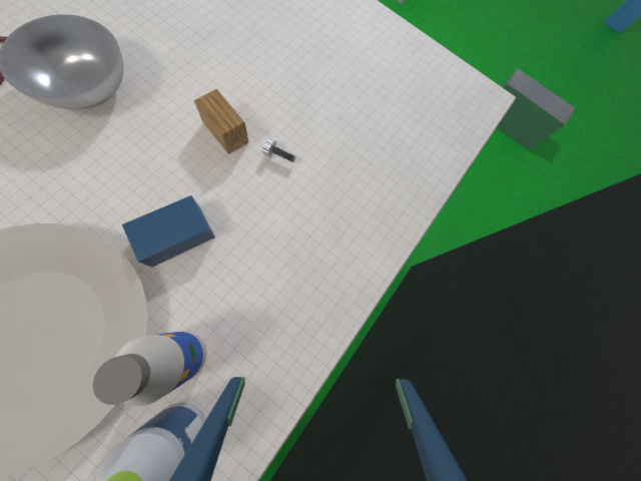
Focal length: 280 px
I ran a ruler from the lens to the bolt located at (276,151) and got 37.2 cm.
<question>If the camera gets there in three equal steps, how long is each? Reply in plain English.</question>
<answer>It works out to 12.4 cm.</answer>
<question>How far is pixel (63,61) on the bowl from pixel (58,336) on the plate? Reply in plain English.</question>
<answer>I get 35.4 cm.</answer>
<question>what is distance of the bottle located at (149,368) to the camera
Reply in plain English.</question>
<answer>That's 20.2 cm.</answer>
